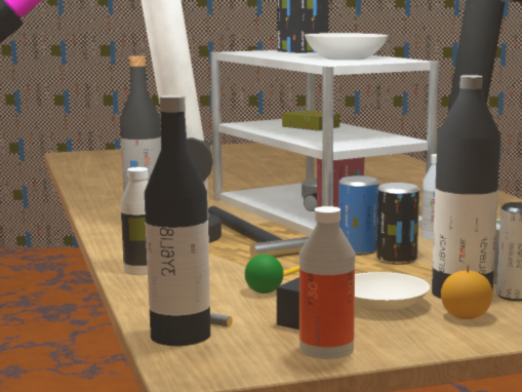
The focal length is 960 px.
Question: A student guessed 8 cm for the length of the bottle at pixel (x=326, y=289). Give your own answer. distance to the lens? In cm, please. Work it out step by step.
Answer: True span ≈ 18.1 cm
Edge pixels: (327, 206), (327, 358)
Span in pixels = 358 − 206 = 152 px
Distance = focal length × true span / span in pixels = 960 × 18.1 / 152 = 114.3 cm
